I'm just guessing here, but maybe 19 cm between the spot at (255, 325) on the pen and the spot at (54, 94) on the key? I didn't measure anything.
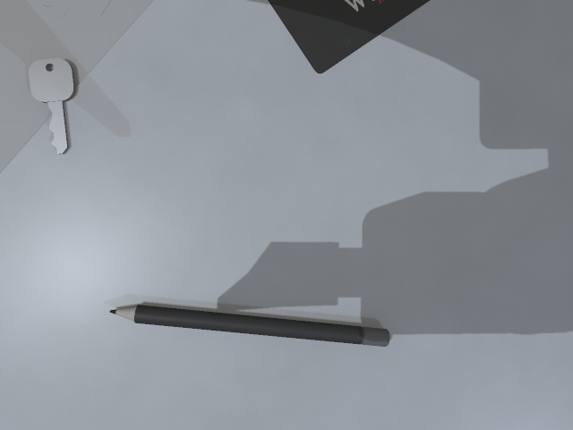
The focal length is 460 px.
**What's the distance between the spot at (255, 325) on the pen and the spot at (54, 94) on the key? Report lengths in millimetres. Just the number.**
153

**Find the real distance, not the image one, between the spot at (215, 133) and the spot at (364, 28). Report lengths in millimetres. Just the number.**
95

